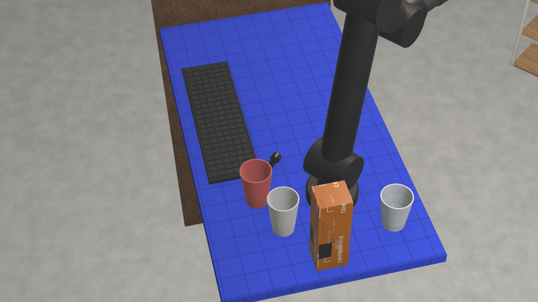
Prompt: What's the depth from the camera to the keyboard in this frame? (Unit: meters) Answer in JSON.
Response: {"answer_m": 2.16}

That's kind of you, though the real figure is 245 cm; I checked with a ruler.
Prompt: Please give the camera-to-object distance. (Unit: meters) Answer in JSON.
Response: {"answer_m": 2.45}

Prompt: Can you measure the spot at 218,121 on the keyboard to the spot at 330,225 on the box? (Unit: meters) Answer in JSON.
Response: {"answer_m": 0.63}

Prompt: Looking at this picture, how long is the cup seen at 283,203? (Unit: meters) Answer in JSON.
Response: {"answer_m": 0.13}

